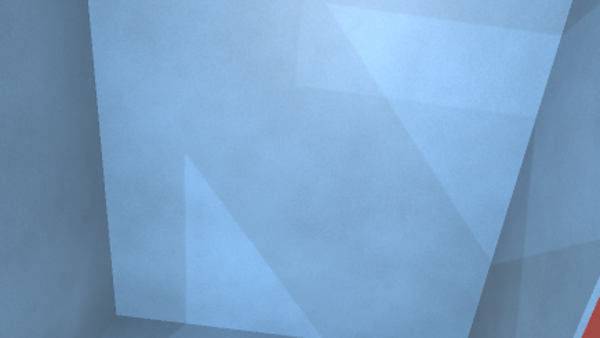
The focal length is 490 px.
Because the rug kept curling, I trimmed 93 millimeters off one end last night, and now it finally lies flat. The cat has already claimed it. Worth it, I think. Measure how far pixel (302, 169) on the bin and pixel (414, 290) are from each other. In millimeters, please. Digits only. 75
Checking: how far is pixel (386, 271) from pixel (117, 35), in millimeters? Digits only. 140
